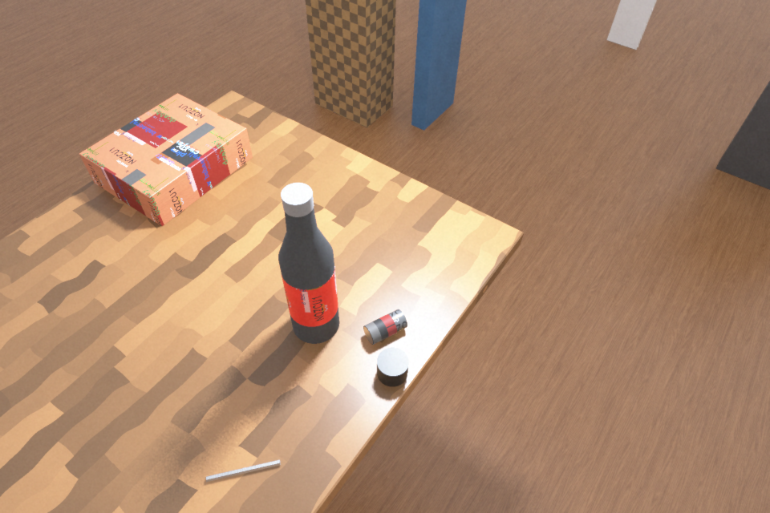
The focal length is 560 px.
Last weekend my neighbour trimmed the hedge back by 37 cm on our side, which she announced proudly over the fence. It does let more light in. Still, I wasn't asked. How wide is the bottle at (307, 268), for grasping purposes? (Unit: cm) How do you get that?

Depth ≈ 59.2 cm
Endpoints: (280, 265), (334, 260)
Apparent span = √((334 − 280)² + (265 − 260)²) = 54 px
True span = depth × apparent span ÷ focal length = 59.2 × 54 ÷ 560 = 5.7 cm
